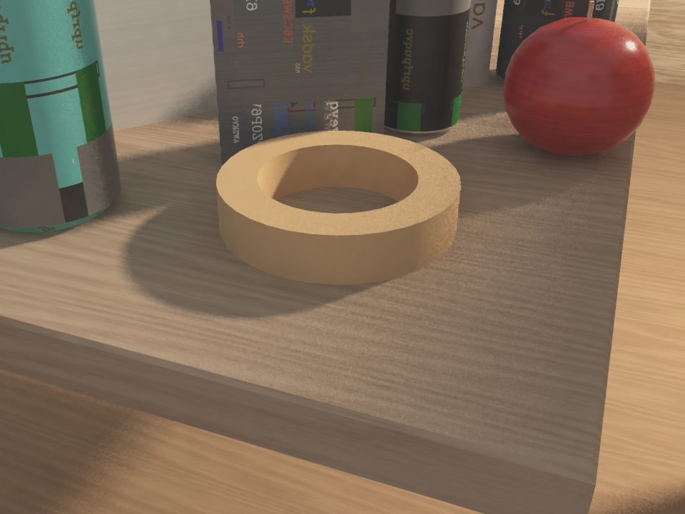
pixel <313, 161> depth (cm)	40
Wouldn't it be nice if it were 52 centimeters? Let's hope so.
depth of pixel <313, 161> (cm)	40
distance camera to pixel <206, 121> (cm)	49
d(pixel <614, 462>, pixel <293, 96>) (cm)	94
